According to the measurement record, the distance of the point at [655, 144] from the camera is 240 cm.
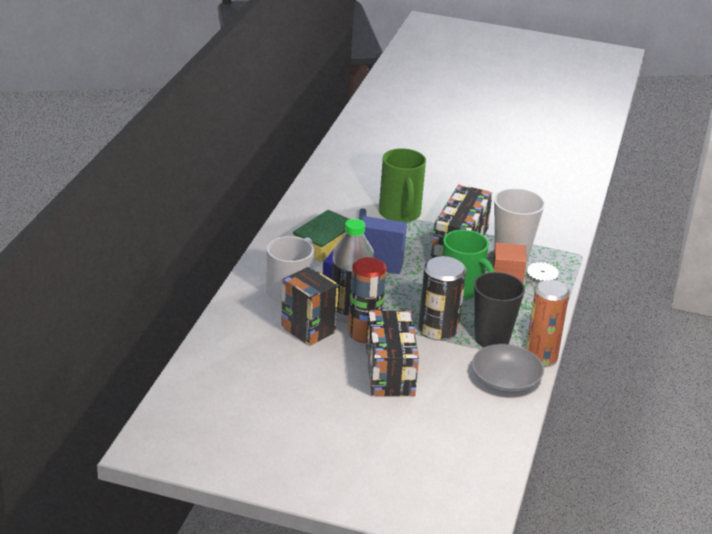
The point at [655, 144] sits 240 cm from the camera.
